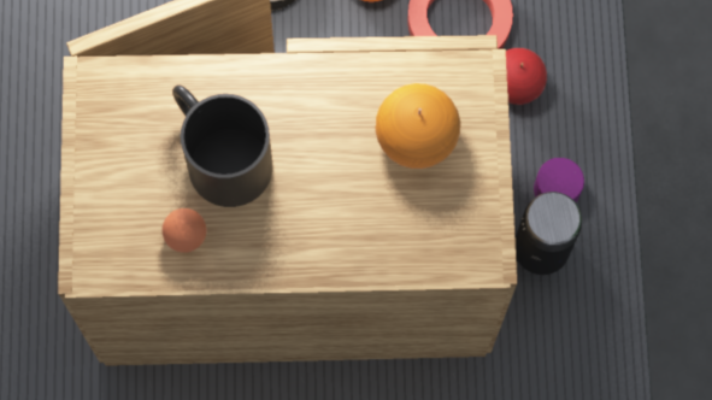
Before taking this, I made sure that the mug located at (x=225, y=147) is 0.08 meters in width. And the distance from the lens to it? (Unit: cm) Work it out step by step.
Real span: about 8.0 cm (given)
Endpoints: (183, 149), (269, 135)
Apparent span = sqrt((269 - 183)^2 + (149 - 135)^2) = 87 px
Focal length: about 1870 px
Distance from the camera = focal length * real span / apparent span = 1870 * 8.0 / 87 = 172.0 cm
